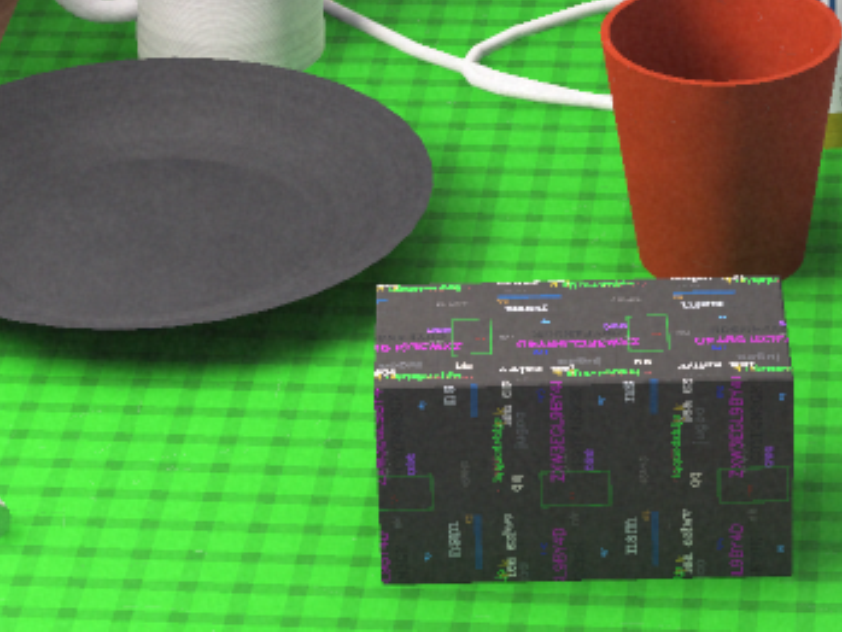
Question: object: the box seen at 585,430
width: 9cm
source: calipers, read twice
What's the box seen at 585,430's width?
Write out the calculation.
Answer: Actual size = 9.0 cm (from the question)
Answer: 9.0 cm
